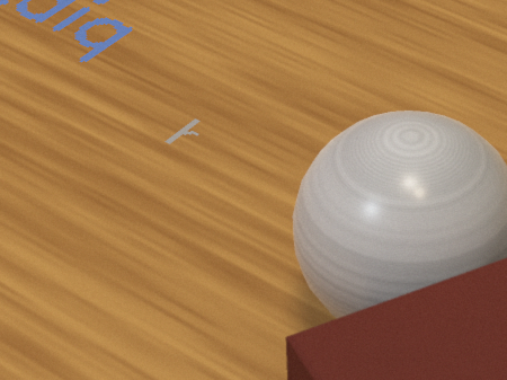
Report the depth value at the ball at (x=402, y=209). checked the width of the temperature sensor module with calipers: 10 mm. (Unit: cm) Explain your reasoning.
Actual size ≈ 3.7 cm
Endpoints: (294, 238), (504, 163)
Apparent size = √((504 − 294)² + (238 − 163)²) = 223 px
Focal length ≈ 1670 px
Distance from the camera = focal length × actual size ÷ apparent size = 1670 × 3.7 ÷ 223 = 27.7 cm
